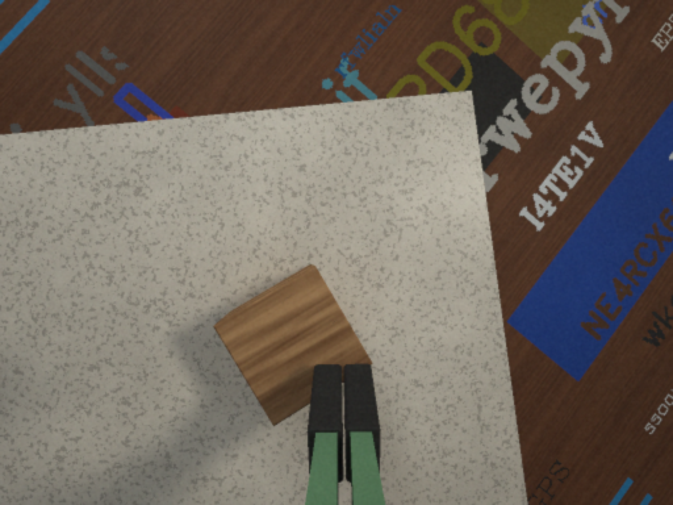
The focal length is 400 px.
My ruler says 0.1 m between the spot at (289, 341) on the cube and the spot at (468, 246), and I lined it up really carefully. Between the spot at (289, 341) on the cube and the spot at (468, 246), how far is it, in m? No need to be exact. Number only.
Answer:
0.1
